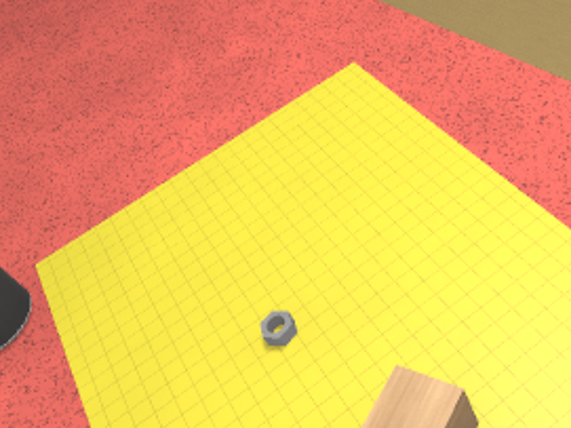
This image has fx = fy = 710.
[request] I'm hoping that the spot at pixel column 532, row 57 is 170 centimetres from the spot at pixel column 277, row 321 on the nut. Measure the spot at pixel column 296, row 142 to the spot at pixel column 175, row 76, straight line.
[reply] 16.2 centimetres
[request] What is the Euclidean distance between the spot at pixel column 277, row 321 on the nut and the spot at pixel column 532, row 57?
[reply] 153.9 centimetres
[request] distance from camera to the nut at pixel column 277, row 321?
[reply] 38 centimetres
